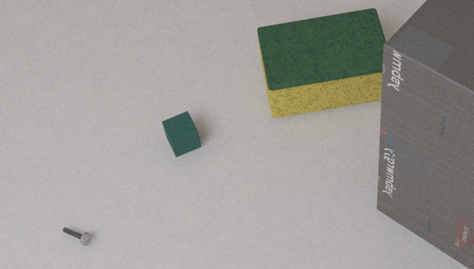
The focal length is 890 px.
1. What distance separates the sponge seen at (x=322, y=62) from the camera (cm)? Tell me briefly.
65.2 cm from the camera.
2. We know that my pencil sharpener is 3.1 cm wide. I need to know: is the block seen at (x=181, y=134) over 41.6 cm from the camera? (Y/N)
Y
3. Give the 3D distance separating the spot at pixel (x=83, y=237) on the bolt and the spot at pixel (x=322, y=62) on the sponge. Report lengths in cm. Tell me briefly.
~21.4 cm
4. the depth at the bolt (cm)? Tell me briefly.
Roughly 62.4 cm from the viewpoint.
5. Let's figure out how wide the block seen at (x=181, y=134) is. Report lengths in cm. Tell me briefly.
roughly 2.3 cm
